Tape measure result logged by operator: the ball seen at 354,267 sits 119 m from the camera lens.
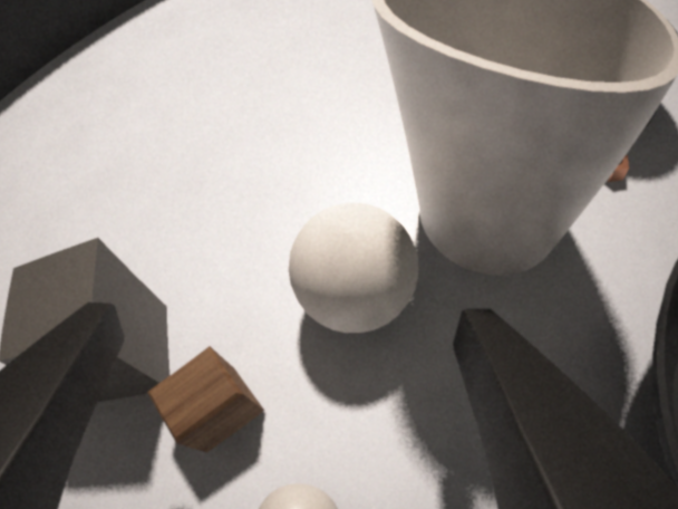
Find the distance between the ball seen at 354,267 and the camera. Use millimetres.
About 119mm, going by the photo. Is 119 m a typo?

